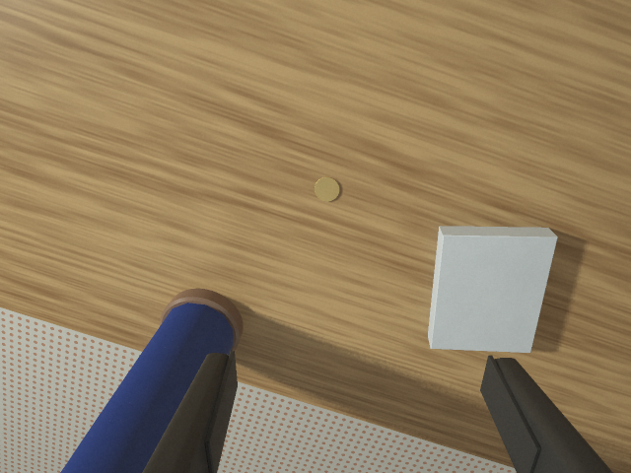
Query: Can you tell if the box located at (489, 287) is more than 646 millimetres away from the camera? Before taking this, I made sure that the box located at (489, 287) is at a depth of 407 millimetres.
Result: No
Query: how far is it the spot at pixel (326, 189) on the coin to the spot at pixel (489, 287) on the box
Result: 181 millimetres
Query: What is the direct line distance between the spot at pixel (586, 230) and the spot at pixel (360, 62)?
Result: 259 millimetres
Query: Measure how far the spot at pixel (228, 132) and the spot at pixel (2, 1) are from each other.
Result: 216 millimetres
